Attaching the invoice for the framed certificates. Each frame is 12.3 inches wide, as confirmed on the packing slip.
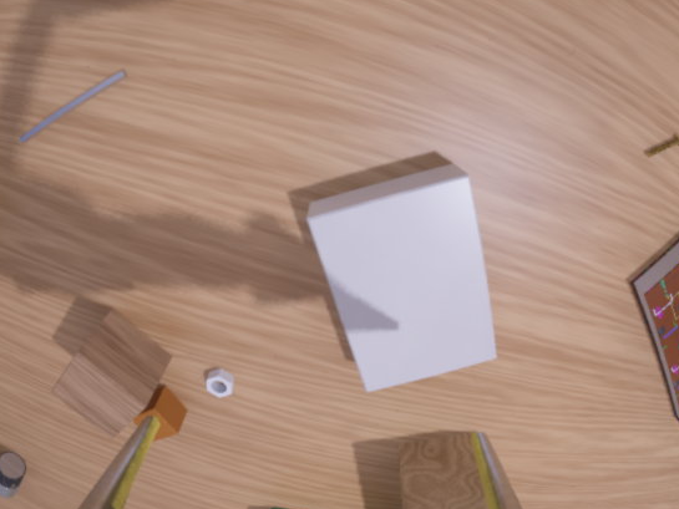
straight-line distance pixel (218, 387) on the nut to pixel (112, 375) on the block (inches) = 2.4
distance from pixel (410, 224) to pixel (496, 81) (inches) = 2.7
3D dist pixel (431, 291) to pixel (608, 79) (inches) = 4.9
